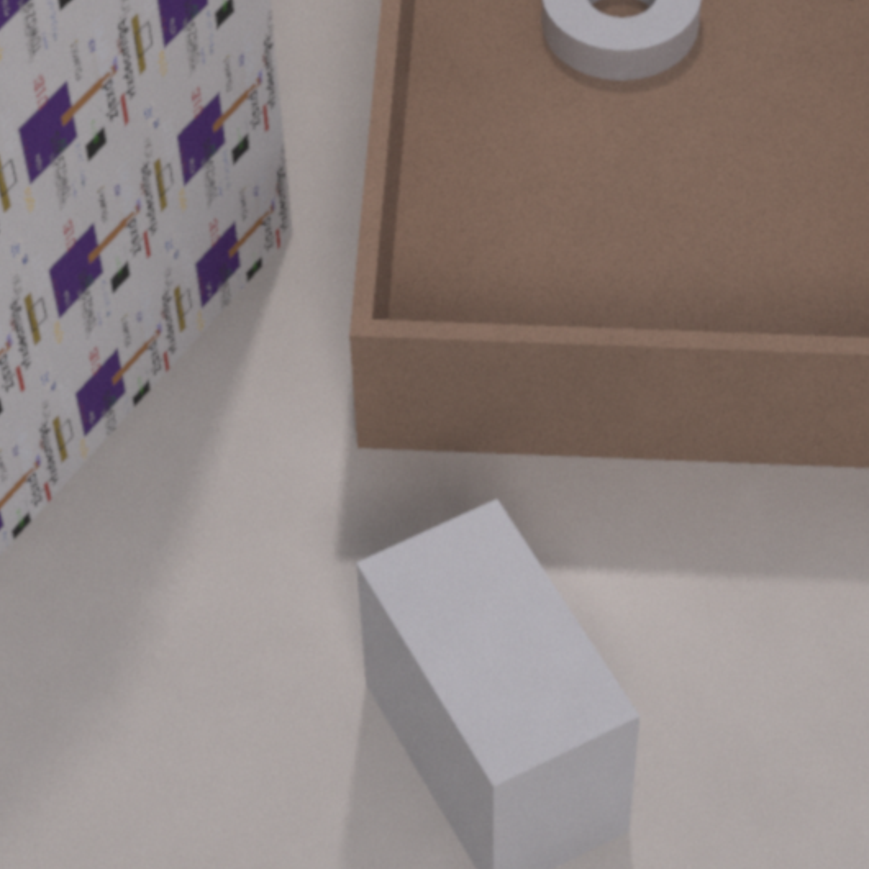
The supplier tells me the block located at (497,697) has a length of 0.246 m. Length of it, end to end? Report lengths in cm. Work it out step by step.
Actual size ≈ 24.6 cm (given)
No estimate is needed, so the answer is 24.6 cm.
